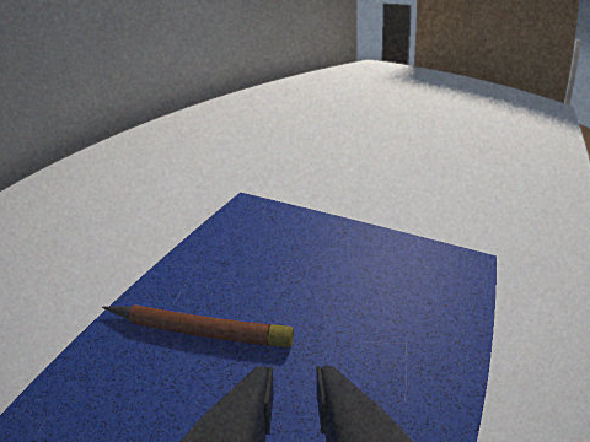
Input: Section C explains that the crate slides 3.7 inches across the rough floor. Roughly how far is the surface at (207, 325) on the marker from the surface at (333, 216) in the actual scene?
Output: 5.9 inches
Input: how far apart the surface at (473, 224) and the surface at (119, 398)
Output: 11.9 inches
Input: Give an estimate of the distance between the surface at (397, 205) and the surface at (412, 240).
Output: 2.1 inches
